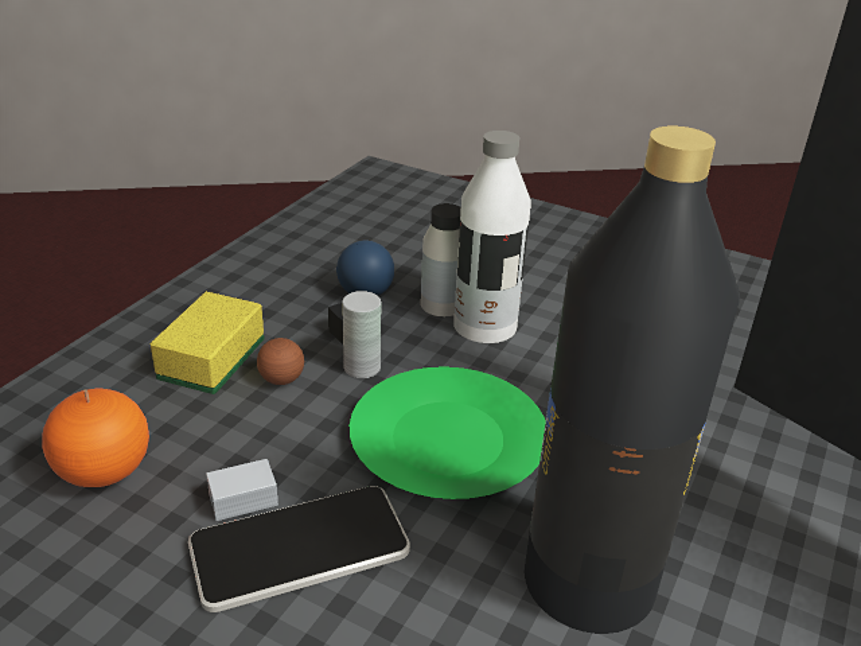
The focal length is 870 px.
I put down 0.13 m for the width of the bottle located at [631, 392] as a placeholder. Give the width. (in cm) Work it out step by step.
Distance ≈ 46.4 cm
Opposite edges: (555, 357), (711, 400)
Size in pixels = √((711 - 555)² + (400 - 357)²) = 162 px
Real size = distance × size in pixels / focal length = 46.4 × 162 / 870 = 8.6 cm
